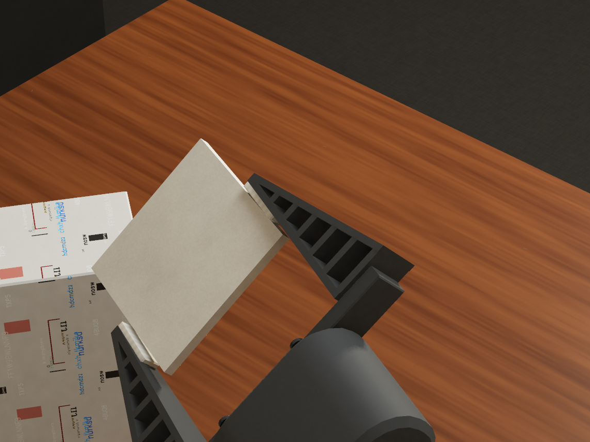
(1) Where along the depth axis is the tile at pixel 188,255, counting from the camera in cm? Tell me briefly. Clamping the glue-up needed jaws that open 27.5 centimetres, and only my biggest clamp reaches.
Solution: The range from the camera to the tile at pixel 188,255 is 61.4 cm.
